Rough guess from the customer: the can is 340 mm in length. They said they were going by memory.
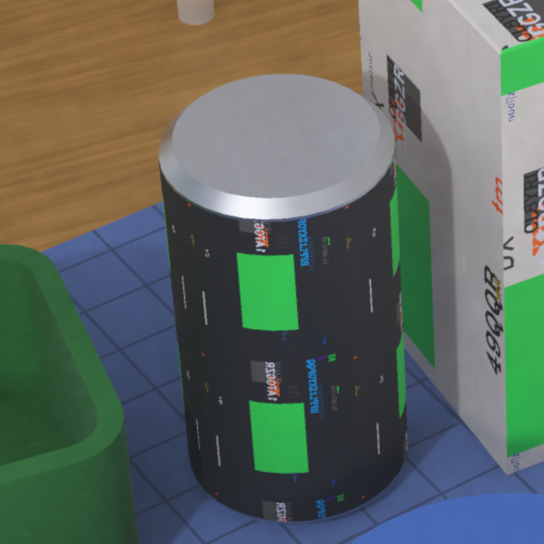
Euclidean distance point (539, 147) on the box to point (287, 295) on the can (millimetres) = 81
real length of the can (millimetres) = 133
